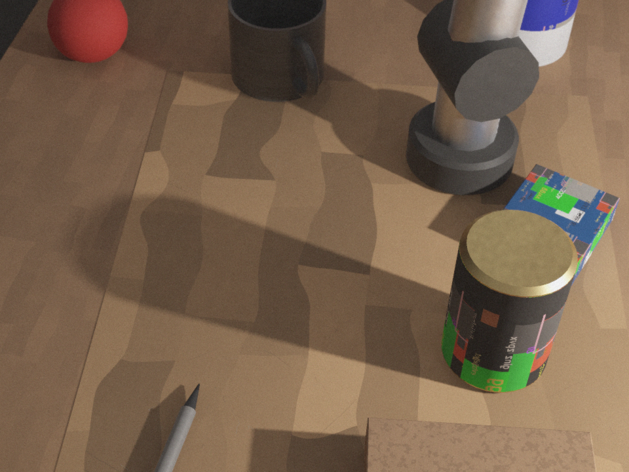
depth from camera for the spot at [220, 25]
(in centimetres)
99
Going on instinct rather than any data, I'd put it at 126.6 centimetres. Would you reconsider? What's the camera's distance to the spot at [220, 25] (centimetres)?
99
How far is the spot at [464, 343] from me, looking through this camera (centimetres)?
67.9
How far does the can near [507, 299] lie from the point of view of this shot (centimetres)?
62.8
